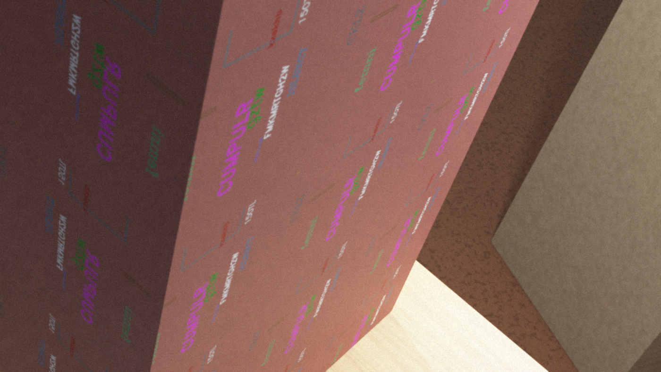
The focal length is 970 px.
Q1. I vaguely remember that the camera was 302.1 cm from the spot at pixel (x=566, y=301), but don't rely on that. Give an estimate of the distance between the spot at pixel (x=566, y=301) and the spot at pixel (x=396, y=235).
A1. It comes to 204.1 cm.

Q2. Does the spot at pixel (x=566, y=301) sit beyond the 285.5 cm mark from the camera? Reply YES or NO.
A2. NO

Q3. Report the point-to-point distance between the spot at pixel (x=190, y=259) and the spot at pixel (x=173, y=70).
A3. Roughly 5.2 cm.

